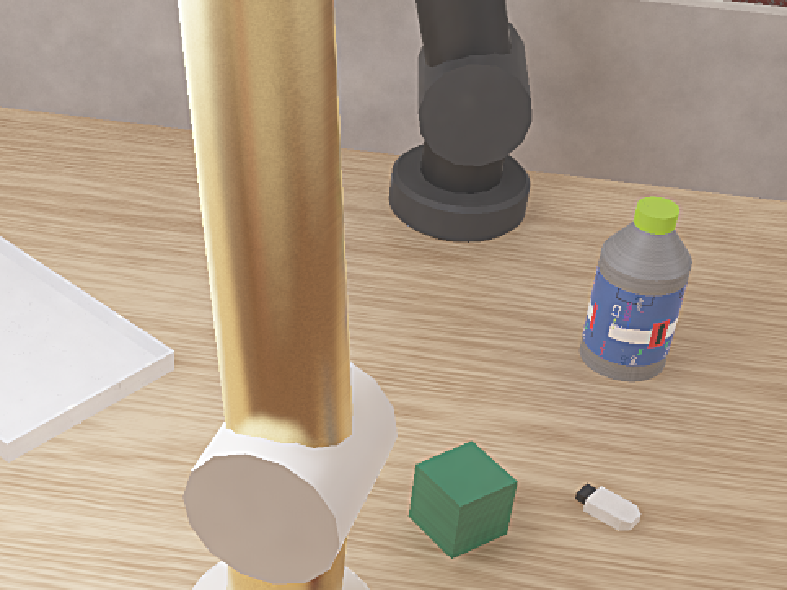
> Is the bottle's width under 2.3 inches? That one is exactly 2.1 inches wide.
yes
